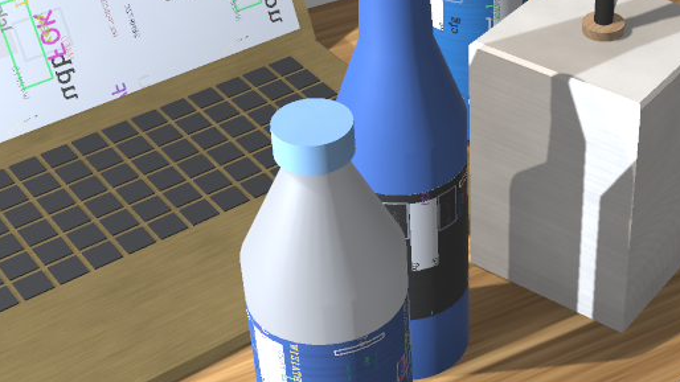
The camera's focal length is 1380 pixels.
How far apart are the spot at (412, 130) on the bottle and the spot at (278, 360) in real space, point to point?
11 cm
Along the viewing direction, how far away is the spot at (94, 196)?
79 cm
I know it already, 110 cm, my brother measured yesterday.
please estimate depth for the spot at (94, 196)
110 cm
